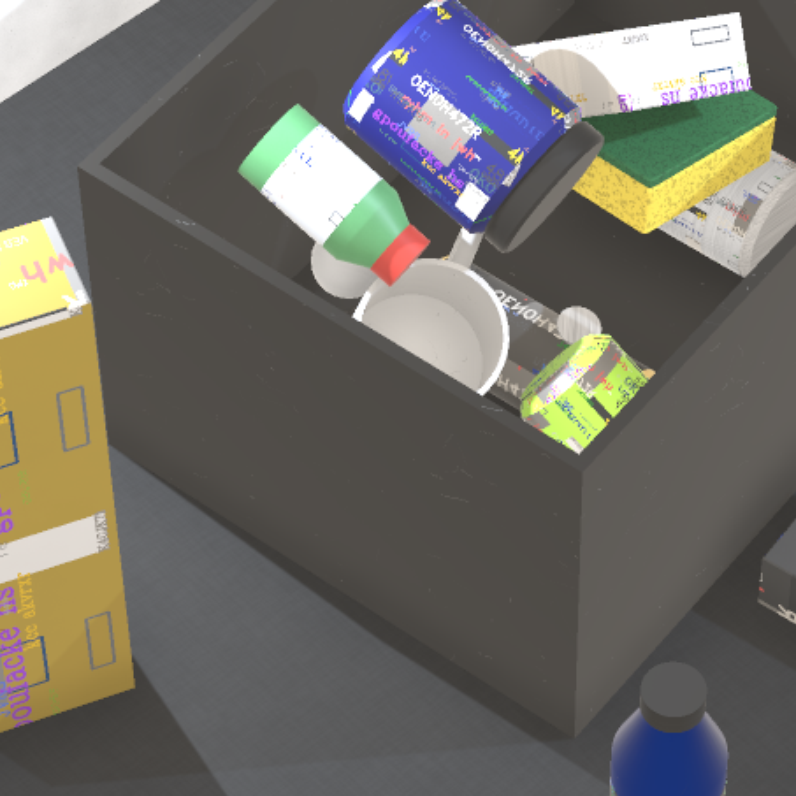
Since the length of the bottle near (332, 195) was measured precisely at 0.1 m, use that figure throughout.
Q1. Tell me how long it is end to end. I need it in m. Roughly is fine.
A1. 0.1 m

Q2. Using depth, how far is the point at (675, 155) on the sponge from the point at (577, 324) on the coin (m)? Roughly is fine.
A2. roughly 0.1 m

